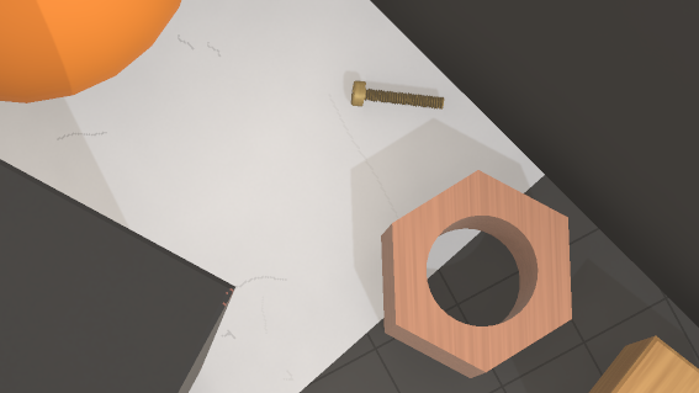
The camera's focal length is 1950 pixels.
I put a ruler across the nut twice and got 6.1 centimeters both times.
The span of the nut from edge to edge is 6.1 centimeters.
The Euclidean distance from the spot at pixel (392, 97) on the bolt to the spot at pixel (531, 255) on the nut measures 6.4 centimeters.
